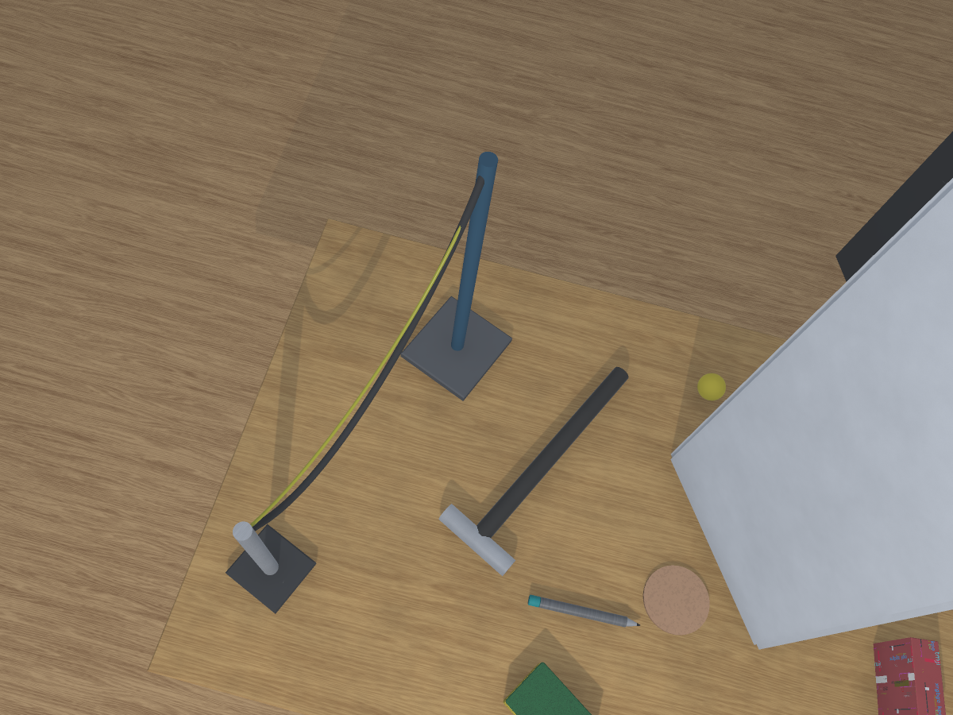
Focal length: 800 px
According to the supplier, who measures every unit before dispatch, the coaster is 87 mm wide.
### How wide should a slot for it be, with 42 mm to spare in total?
129 mm.

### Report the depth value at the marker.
Approx. 1020 mm.

